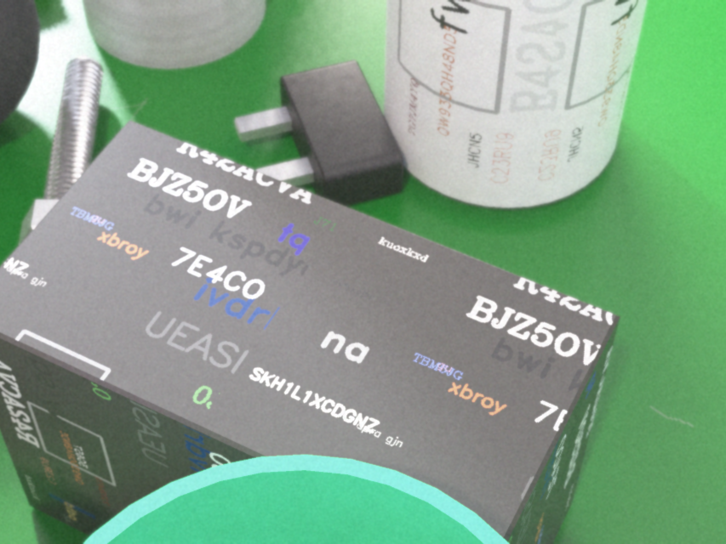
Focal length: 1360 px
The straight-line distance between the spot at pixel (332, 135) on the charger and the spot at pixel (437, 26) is 0.06 metres.
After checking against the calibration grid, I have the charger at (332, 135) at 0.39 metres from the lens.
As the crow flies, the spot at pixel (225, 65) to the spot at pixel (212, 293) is 0.17 metres.
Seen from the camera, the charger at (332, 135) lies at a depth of 0.39 metres.
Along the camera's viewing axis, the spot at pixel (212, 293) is 0.28 metres out.
